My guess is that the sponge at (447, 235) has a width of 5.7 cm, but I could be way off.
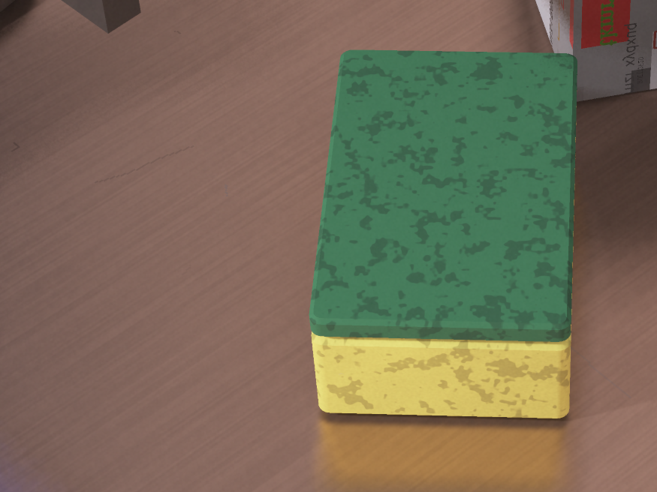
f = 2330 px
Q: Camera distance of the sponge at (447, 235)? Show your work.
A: Real size ≈ 5.7 cm
Edge pixels: (319, 230), (573, 236)
Size in pixels = √((573 - 319)² + (236 - 230)²) = 254 px
Depth = focal length · real size / size in pixels = 2330 · 5.7 / 254 = 52.3 cm
